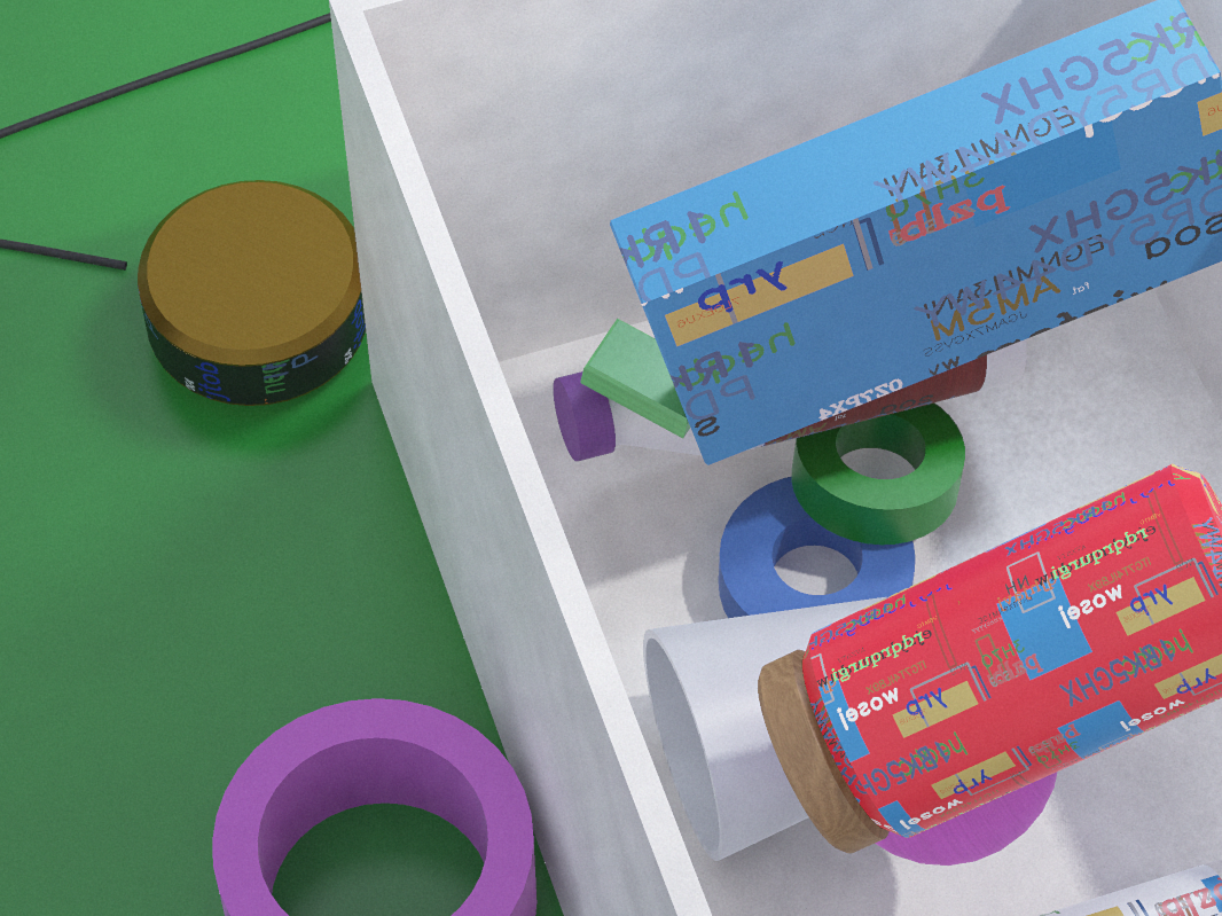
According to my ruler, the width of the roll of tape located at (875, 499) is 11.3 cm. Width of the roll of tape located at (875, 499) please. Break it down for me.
True size = 11.3 cm (as stated)
There's nothing to calculate: the width is 11.3 cm.
